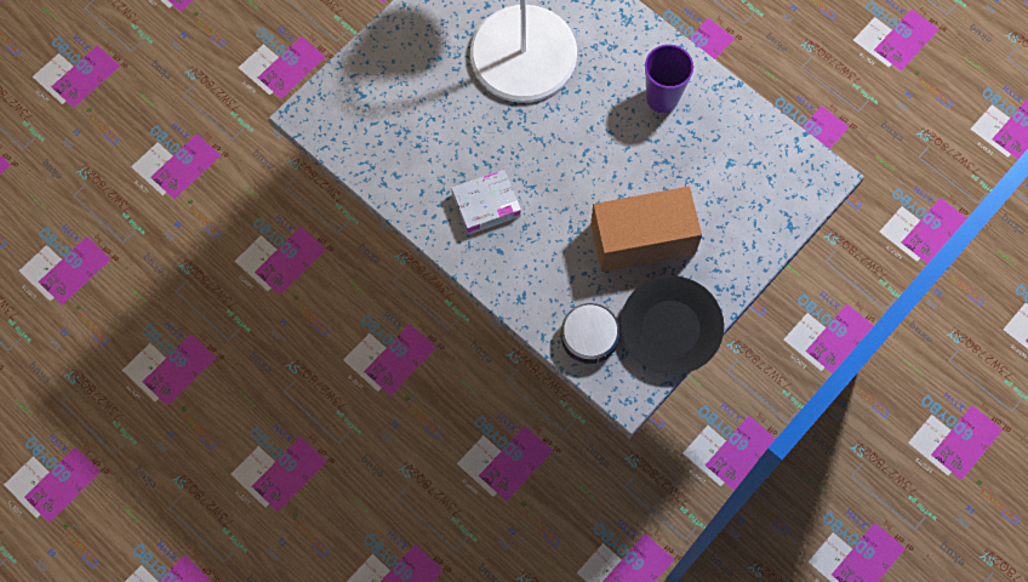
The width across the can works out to 0.08 metres.
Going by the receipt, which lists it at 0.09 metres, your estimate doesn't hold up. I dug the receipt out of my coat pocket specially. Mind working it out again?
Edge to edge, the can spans 0.09 metres.
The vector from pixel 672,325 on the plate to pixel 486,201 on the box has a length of 0.36 metres.
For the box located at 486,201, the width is 0.1 metres.
